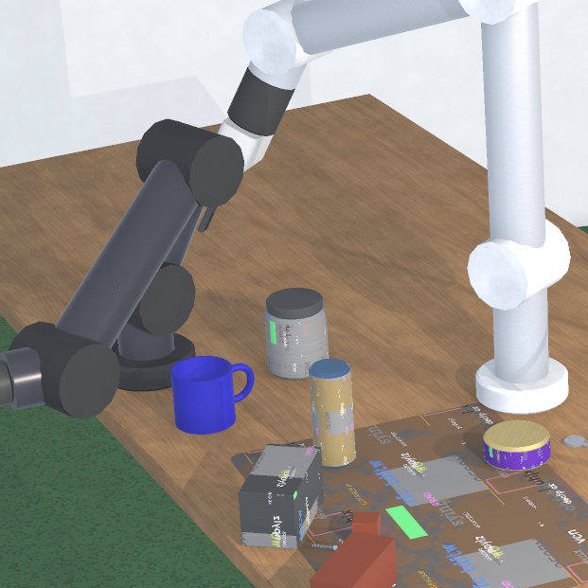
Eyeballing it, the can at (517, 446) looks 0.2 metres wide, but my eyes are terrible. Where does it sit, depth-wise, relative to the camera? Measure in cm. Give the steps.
True size ~ 8.3 cm
Opposite edges: (484, 445), (549, 445)
Size in pixels = 549 - 484 = 65 px
Focal length ~ 2630 px
Depth = focal length * true size / size in pixels = 2630 * 8.3 / 65 = 335.8 cm
